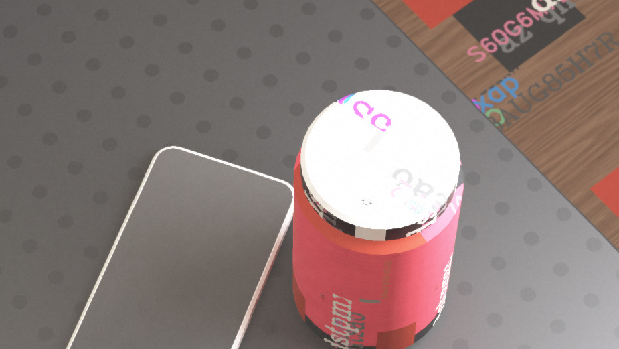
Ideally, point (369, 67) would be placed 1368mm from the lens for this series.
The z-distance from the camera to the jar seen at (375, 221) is 887mm.
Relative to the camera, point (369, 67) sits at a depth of 1081mm.
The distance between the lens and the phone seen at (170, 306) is 1005mm.
